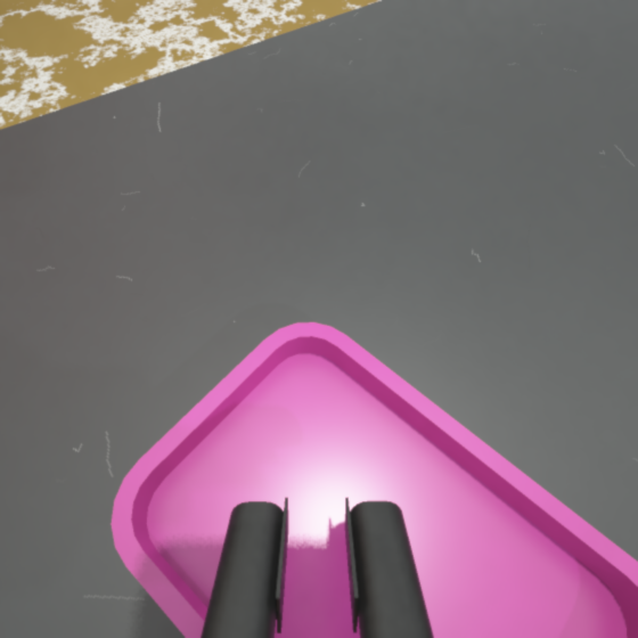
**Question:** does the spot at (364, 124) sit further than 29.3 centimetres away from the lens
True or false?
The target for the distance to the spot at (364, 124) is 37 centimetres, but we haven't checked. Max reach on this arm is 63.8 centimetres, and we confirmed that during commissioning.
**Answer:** false

